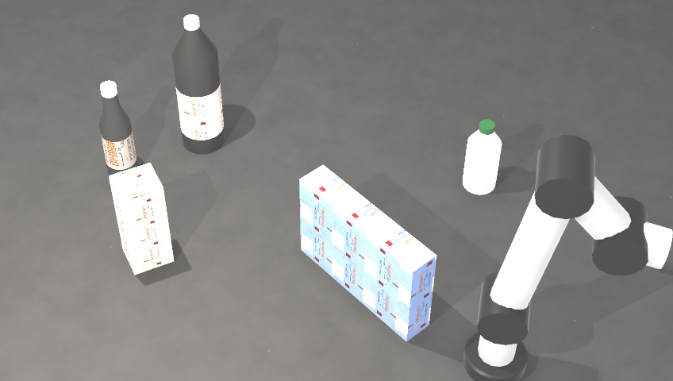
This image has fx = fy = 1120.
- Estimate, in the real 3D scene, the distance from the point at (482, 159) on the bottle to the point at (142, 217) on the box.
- 66 cm.
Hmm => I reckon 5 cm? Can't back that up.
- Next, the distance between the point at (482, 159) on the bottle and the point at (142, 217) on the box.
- 66 cm.
